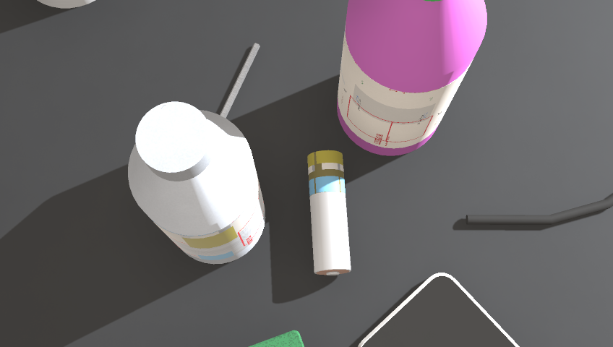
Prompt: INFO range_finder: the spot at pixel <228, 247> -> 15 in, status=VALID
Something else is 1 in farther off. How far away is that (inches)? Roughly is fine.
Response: 16 in.

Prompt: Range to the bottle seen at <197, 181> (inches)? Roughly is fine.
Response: Approx. 12 in.

